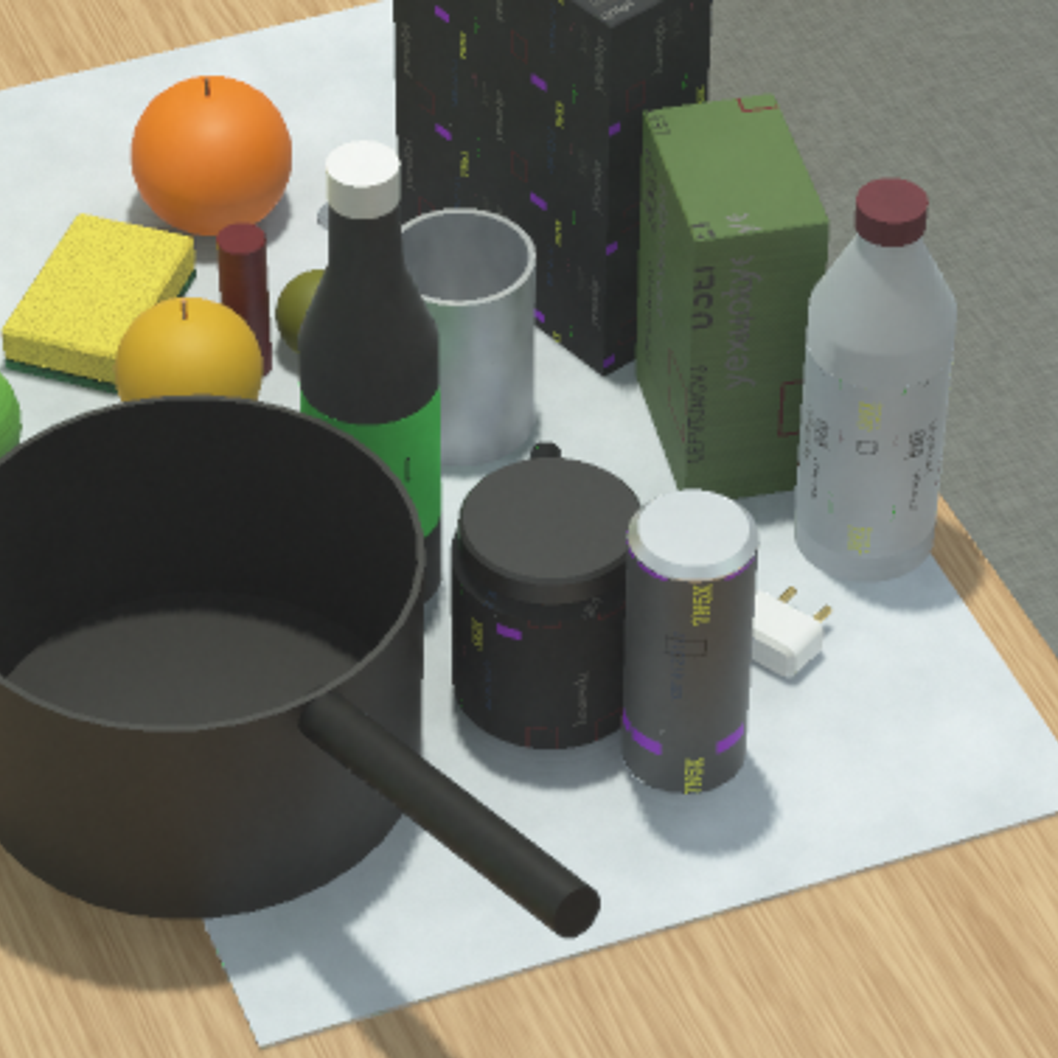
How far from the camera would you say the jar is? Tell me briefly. Approximately 1.67 m.
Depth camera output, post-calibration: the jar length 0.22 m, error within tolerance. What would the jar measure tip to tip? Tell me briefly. From what you told me, 0.22 m.
